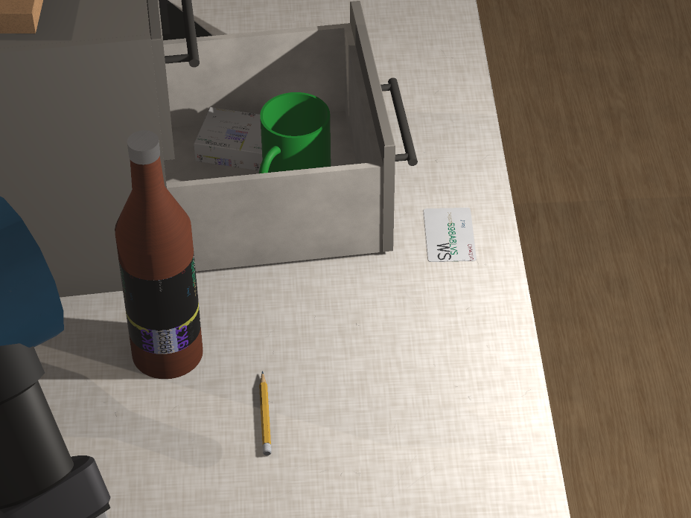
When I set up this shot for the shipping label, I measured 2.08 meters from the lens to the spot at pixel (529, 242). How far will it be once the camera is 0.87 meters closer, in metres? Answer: 1.21
